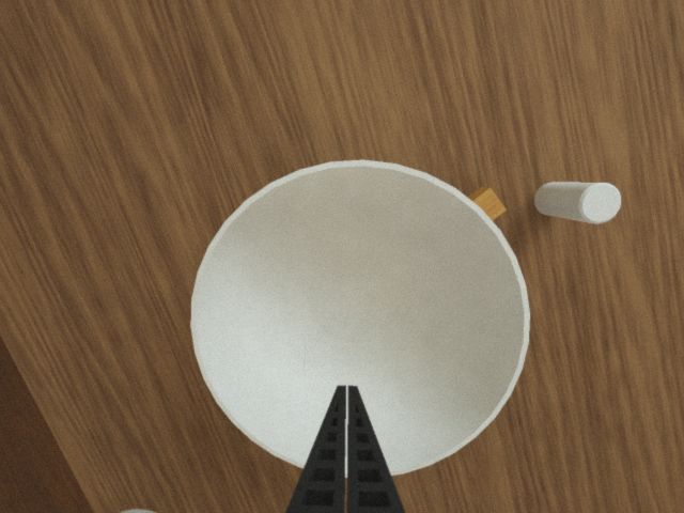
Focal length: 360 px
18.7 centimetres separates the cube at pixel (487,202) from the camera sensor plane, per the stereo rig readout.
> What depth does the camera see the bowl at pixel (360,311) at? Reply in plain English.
The bowl at pixel (360,311) sits 21.5 centimetres from the camera.
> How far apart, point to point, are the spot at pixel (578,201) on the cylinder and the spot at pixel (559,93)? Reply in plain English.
Going straight from the spot at pixel (578,201) on the cylinder to the spot at pixel (559,93) covers 6.9 centimetres.
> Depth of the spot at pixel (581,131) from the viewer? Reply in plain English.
The range from the camera to the spot at pixel (581,131) is 19.2 centimetres.
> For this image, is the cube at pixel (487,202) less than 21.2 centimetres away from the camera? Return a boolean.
True
